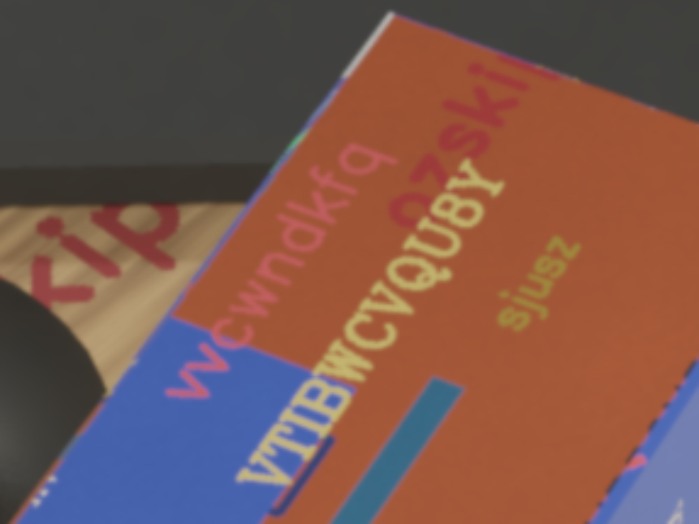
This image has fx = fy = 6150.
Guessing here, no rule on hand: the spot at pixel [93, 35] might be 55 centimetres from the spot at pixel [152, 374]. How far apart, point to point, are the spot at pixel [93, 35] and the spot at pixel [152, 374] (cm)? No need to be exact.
24
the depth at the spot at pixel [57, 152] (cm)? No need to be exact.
66
